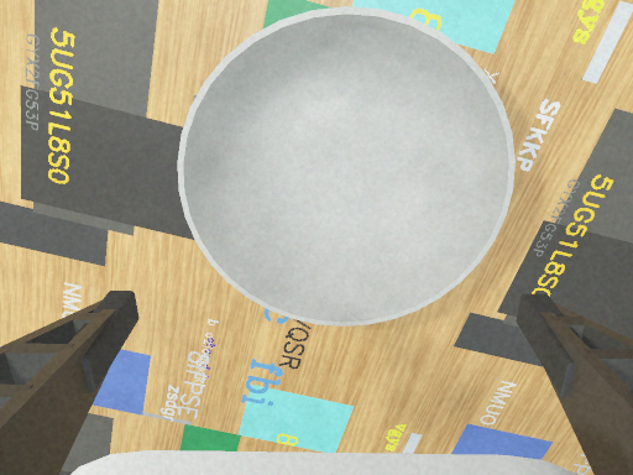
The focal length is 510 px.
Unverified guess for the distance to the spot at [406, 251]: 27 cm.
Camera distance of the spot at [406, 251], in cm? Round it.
30 cm.
